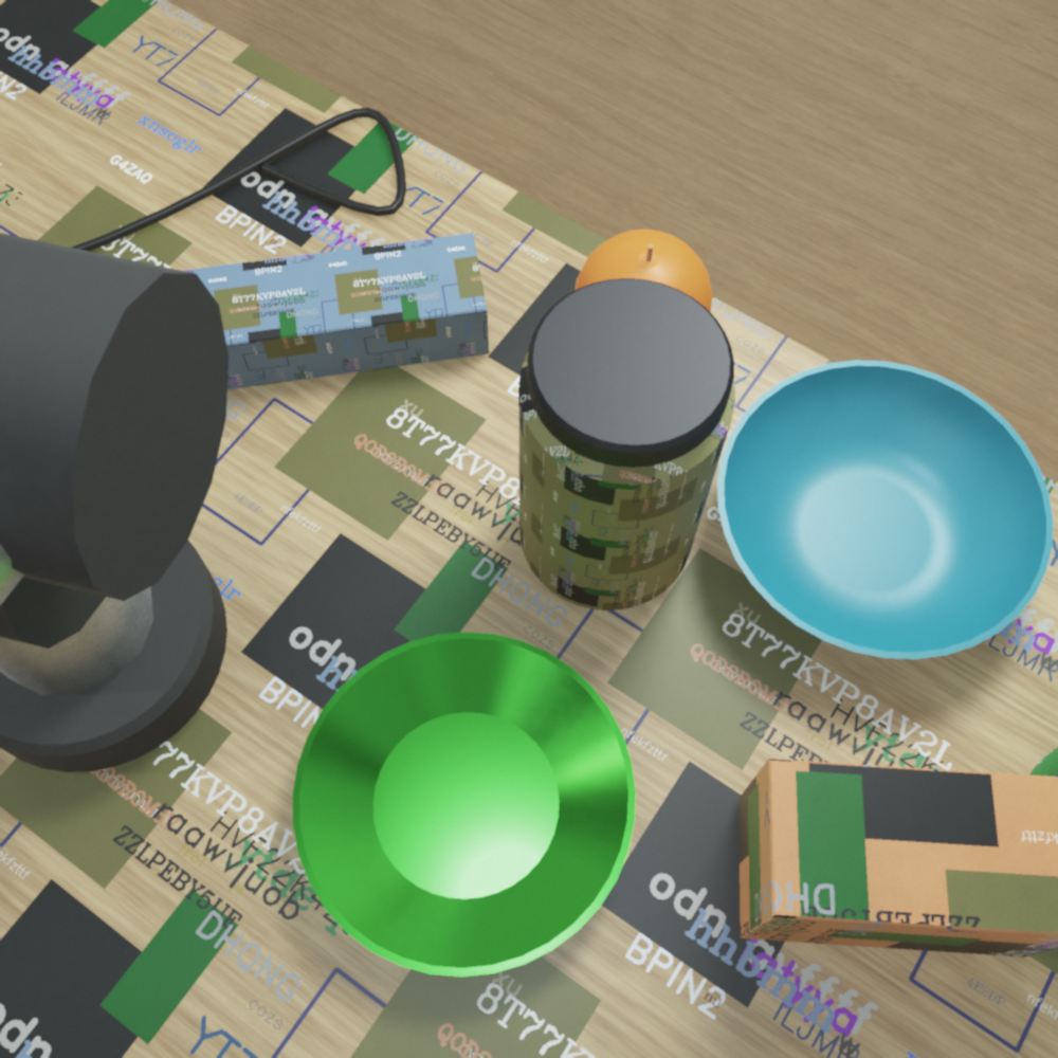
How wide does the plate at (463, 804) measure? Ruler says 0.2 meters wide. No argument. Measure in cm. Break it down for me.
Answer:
Actual size = 20.0 cm, as given
Answer: 20.0 cm
